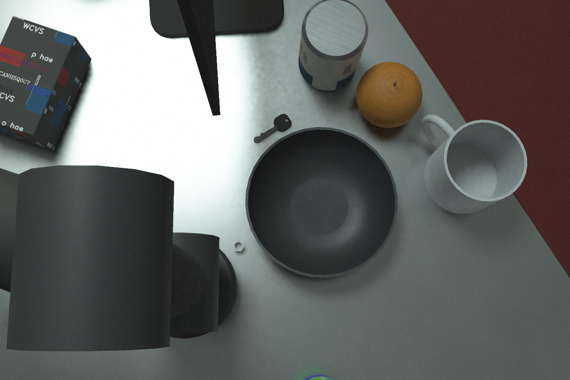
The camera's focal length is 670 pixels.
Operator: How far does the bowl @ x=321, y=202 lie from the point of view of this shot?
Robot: approx. 81.6 cm
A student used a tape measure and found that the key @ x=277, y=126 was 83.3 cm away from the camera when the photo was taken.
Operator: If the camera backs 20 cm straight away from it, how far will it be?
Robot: 103.3 cm
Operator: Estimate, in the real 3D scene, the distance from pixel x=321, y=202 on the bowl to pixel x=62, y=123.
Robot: approx. 33.1 cm
